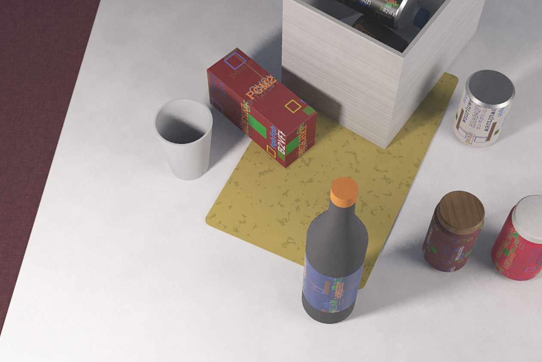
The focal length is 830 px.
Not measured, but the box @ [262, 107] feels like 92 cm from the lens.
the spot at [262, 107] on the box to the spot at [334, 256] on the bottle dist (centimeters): 34
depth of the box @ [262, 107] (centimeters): 125
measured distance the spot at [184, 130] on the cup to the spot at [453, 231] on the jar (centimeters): 44
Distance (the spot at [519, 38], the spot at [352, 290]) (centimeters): 62
